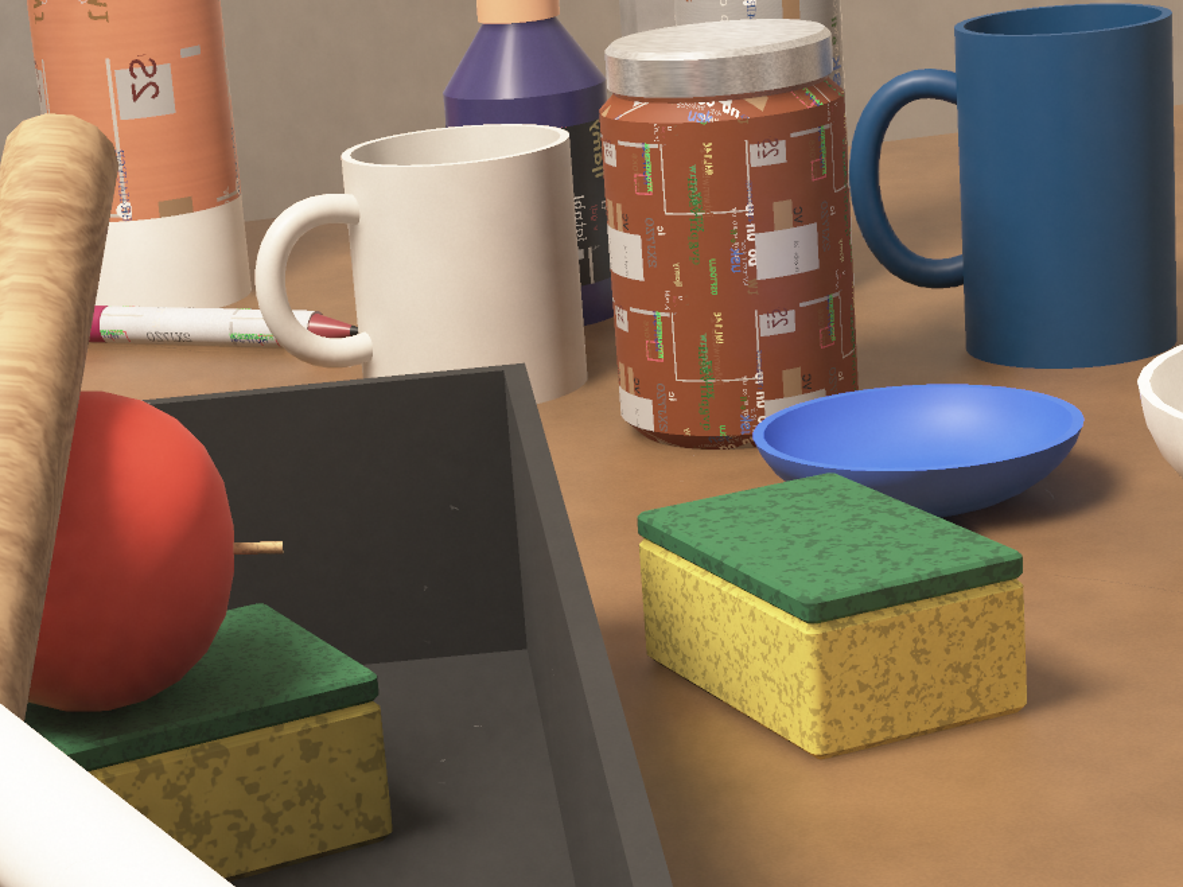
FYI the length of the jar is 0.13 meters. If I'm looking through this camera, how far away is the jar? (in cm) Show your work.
Physical size ≈ 13.0 cm (as stated)
Edges: (716, 22), (746, 447)
Size in pixels = √((746 - 716)² + (447 - 22)²) = 426 px
Focal length ≈ 2980 px
Distance from the camera = focal length × physical size / size in pixels = 2980 × 13.0 / 426 = 90.9 cm
